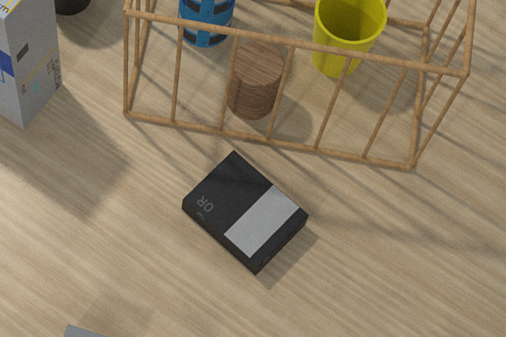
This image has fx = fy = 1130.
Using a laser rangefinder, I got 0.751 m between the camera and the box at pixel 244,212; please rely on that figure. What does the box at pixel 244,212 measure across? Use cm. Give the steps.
Depth: about 75.1 cm, as given
Endpoints: (206, 176), (283, 246)
Size in pixels = sqrt((283 - 206)^2 + (246 - 176)^2) = 104 px
Real size = depth * size in pixels / focal length = 75.1 * 104 / 1130 = 6.9 cm
